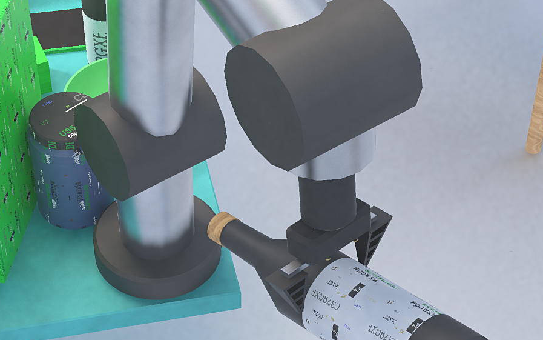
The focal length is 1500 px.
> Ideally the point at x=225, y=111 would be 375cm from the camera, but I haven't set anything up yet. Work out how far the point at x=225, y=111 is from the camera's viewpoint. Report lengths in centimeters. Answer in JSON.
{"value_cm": 274}
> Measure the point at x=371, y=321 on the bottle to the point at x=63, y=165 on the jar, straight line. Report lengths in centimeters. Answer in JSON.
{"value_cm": 48}
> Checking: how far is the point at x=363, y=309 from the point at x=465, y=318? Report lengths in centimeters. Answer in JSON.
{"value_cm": 117}
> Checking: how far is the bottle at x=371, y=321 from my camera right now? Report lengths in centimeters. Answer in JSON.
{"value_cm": 127}
